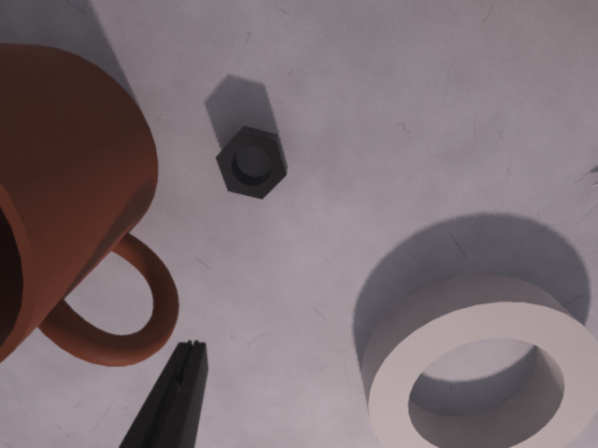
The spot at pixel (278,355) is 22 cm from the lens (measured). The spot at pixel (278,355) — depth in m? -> 0.22 m
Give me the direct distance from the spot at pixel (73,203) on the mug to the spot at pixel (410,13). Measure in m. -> 0.138 m
